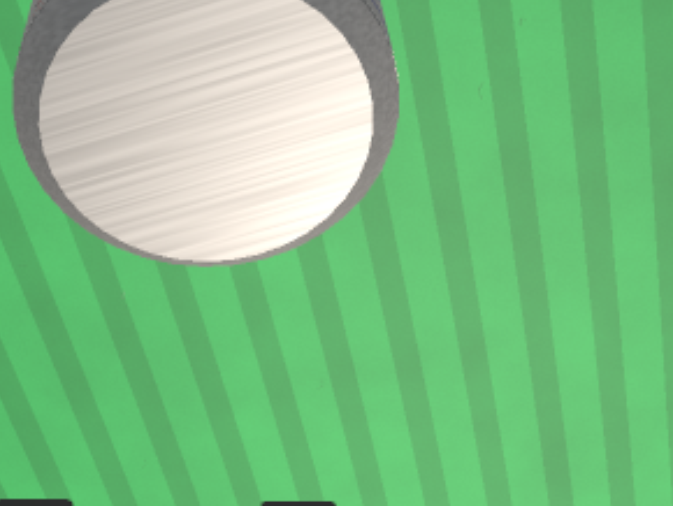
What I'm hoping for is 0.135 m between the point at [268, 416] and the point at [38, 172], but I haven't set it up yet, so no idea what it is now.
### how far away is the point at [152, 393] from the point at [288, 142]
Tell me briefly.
Around 0.219 m, point to point.

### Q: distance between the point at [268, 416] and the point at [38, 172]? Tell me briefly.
I'd say 0.221 m.

